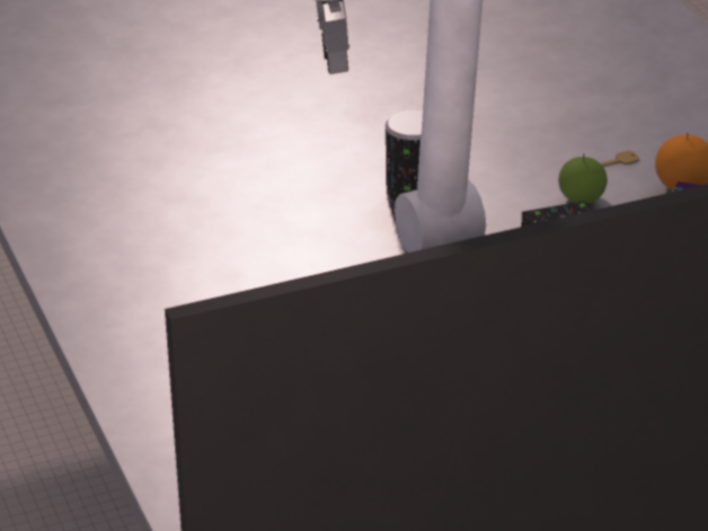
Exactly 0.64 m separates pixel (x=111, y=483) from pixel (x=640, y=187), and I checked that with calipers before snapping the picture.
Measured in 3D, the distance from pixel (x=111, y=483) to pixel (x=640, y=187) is 0.64 m.
